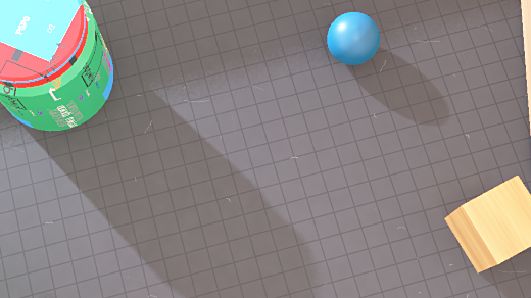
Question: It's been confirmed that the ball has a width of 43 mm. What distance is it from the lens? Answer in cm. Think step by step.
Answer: Actual span ≈ 4.3 cm (from the question)
Endpoints: (327, 38), (379, 38)
Span in pixels = 379 − 327 = 52 px
Focal length ≈ 740 px
Depth = focal length × actual span ÷ span in pixels = 740 × 4.3 ÷ 52 = 61.2 cm
